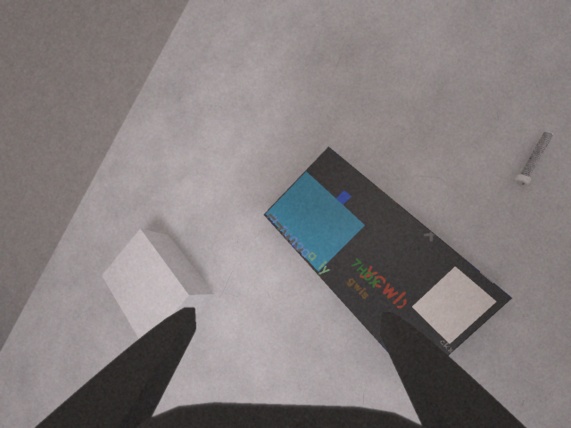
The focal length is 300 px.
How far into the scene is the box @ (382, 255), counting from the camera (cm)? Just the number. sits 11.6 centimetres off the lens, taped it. 11.6
